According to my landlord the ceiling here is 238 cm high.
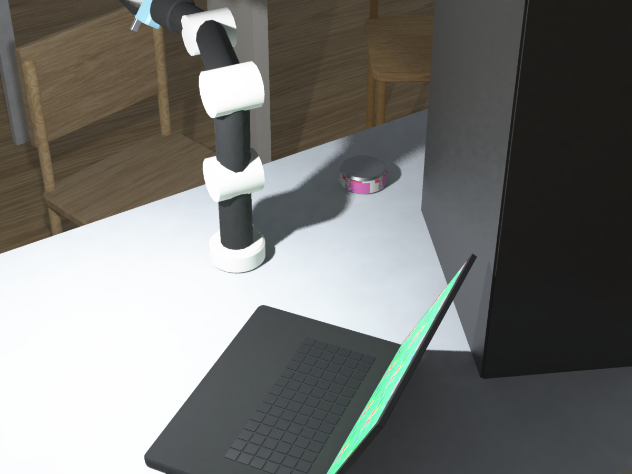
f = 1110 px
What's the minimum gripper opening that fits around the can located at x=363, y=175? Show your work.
Distance ≈ 199.1 cm
Edges: (339, 174), (386, 174)
Apparent size = 386 − 339 = 47 px
Real size = distance × apparent size ÷ focal length = 199.1 × 47 ÷ 1110 = 8.4 cm
